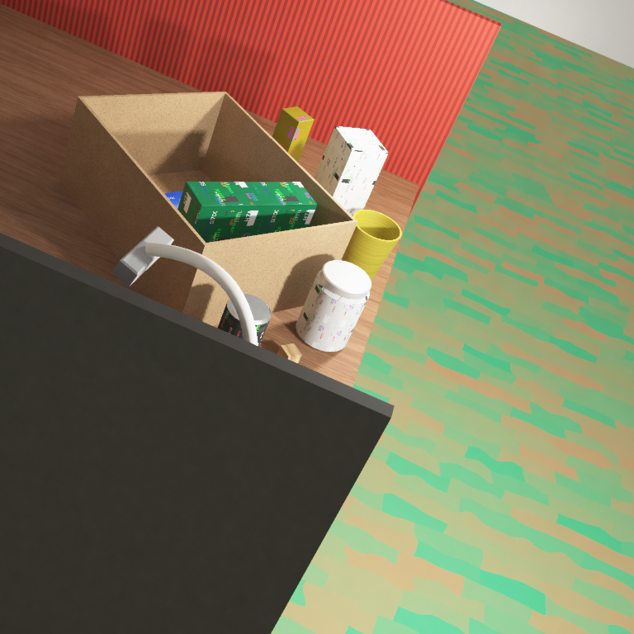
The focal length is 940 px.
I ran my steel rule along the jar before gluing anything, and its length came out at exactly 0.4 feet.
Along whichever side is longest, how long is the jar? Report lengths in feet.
0.4 feet

